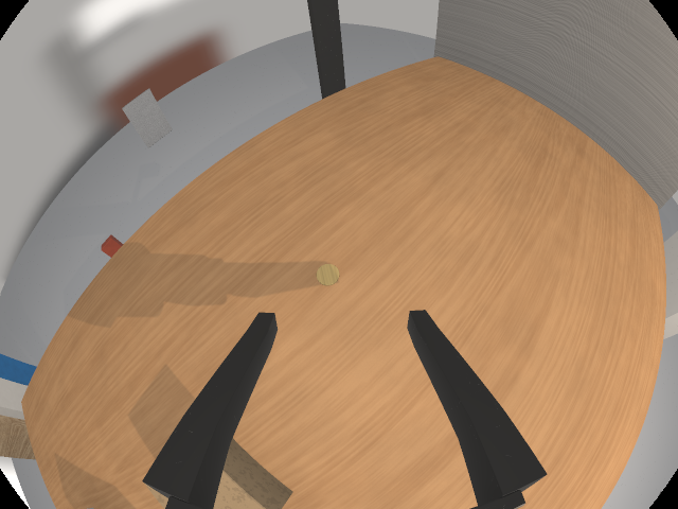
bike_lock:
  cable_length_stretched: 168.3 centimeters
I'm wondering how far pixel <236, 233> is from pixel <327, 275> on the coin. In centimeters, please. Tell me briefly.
The distance is about 10.5 centimeters.
